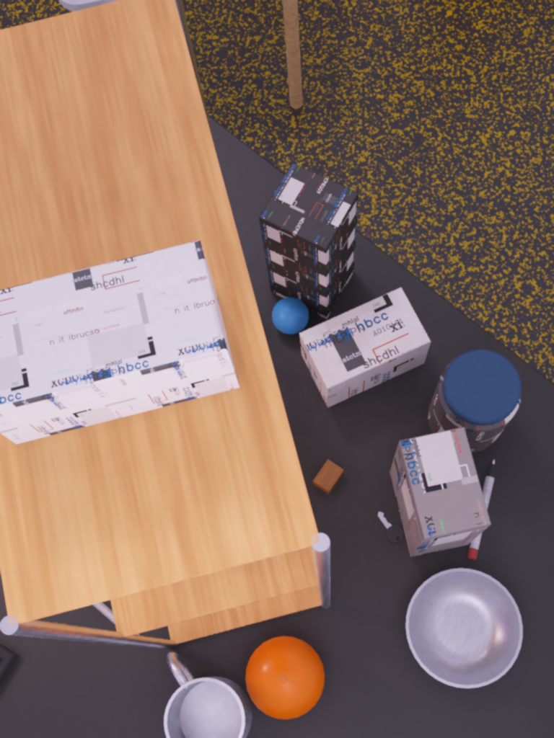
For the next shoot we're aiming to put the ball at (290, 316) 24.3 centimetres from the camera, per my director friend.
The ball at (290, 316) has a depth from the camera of 106.6 centimetres.
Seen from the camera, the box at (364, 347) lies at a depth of 101.1 centimetres.
